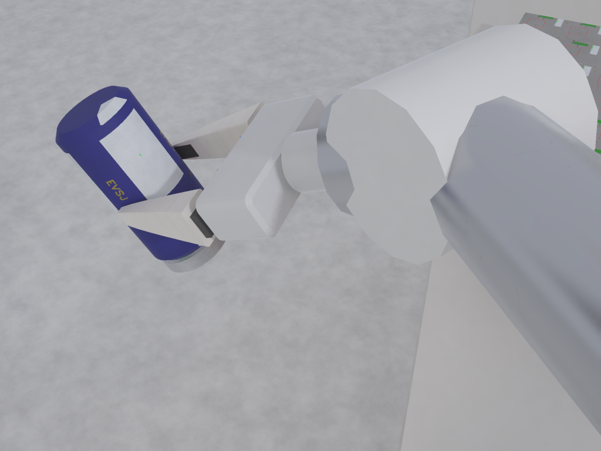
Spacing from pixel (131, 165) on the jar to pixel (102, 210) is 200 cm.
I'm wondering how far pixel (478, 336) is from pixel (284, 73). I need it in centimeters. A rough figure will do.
262
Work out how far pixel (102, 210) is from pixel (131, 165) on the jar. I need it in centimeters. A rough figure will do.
200
